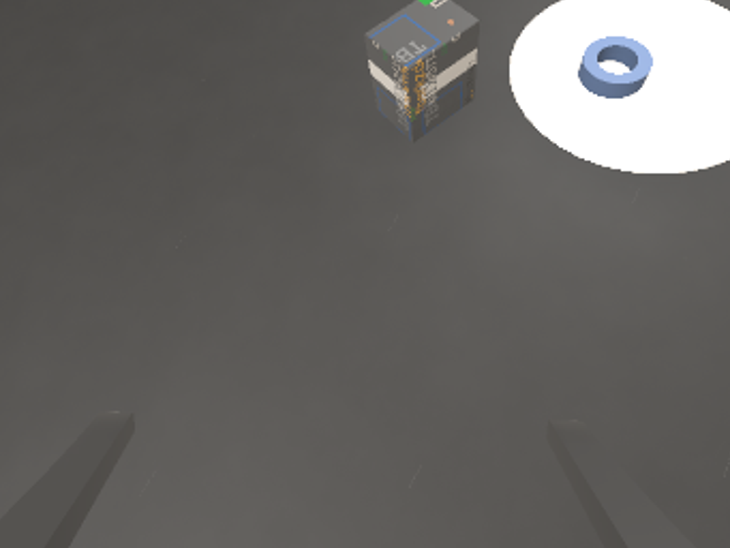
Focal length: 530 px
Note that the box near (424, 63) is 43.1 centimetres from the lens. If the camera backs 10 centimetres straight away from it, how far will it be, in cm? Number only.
53.1
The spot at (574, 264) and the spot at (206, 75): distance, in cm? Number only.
44.4
